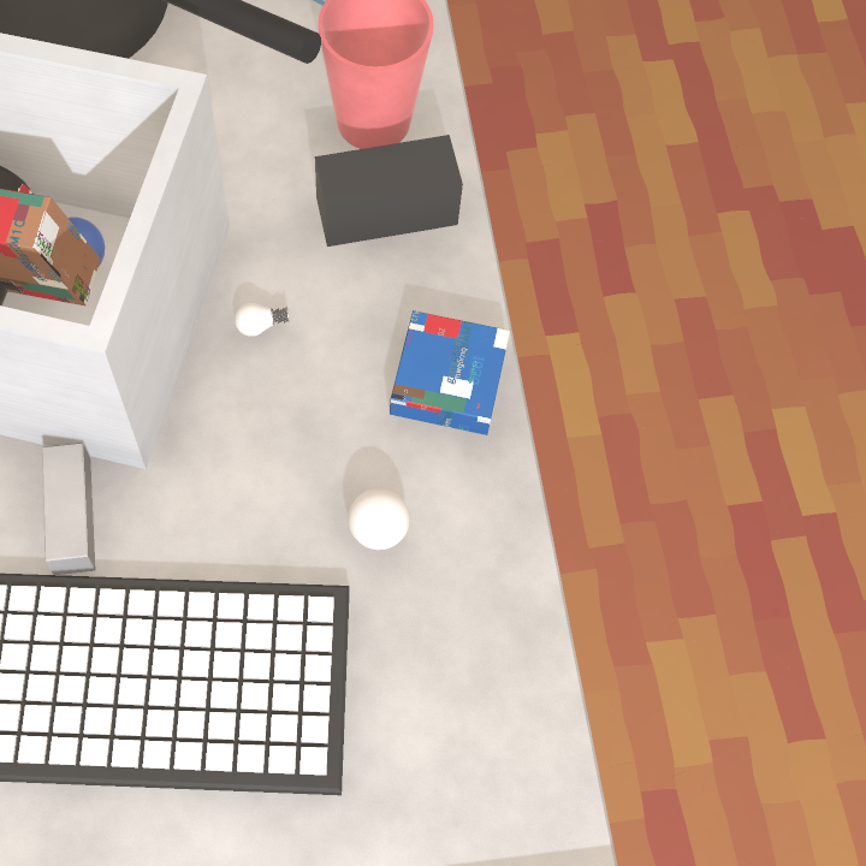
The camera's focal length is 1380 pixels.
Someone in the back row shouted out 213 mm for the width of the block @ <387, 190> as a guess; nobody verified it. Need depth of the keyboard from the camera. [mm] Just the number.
855

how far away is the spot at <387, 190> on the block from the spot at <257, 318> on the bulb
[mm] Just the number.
127

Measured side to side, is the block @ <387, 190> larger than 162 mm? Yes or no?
No

